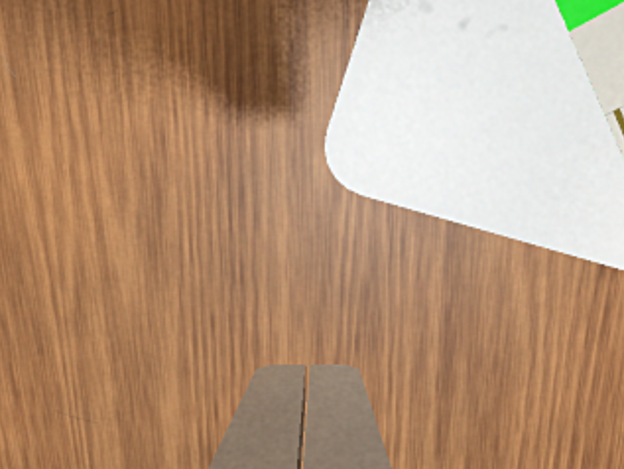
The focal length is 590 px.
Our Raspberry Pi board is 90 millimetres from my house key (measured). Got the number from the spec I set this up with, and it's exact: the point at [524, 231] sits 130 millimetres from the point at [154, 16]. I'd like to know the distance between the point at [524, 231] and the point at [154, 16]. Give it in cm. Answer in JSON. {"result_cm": 13}
